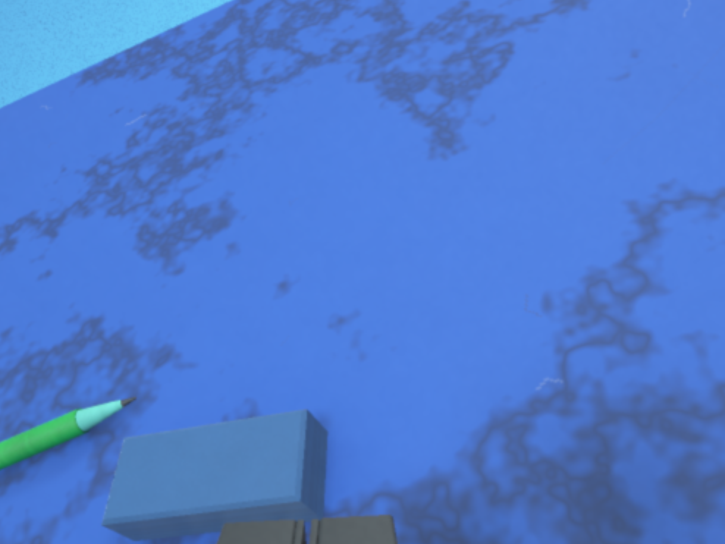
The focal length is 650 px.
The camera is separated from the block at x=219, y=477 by 15.9 centimetres.
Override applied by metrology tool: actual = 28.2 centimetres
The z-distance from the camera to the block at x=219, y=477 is 28.2 centimetres.
